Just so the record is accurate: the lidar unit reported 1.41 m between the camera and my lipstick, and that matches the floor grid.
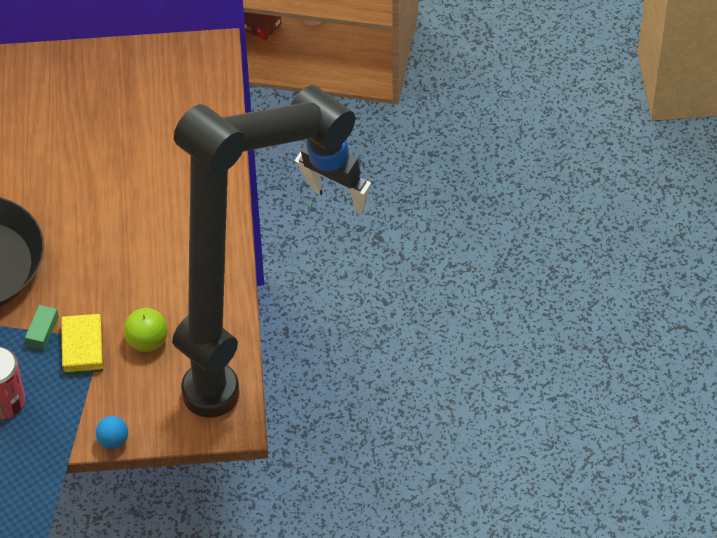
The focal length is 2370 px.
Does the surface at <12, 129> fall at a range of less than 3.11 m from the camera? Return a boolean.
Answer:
False
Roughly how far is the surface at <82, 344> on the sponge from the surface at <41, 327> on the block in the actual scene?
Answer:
Looks like 0.08 m.
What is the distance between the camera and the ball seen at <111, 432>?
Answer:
Close to 3.78 m.
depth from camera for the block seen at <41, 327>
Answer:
The depth is 3.93 m.
